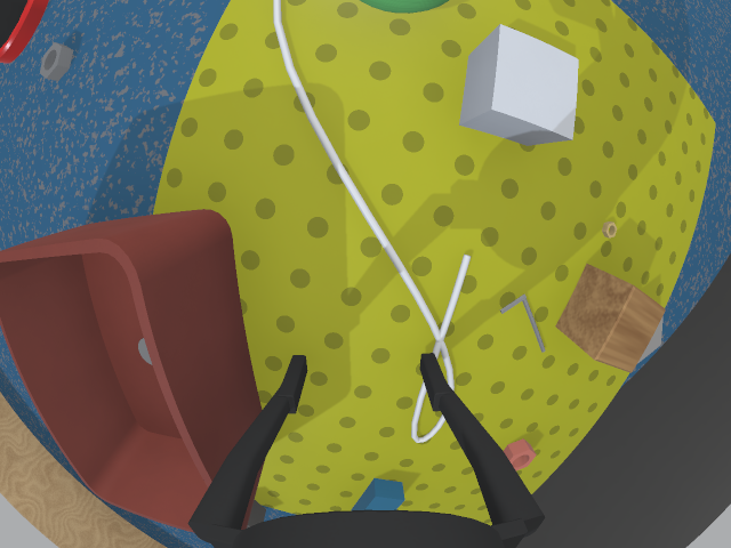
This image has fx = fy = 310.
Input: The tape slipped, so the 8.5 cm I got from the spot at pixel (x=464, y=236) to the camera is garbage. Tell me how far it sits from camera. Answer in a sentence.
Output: The spot at pixel (x=464, y=236) sits about 16.3 cm away.
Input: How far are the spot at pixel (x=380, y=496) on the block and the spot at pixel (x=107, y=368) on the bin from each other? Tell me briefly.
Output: Around 23.3 cm.
